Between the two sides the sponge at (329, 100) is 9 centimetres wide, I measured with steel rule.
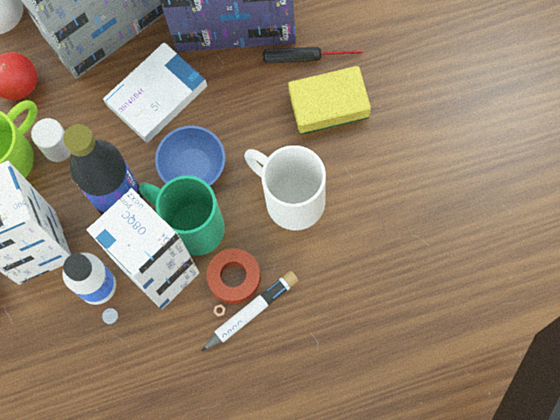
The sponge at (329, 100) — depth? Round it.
175 centimetres
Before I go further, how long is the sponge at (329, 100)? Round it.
13 centimetres
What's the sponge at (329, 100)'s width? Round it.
9 centimetres
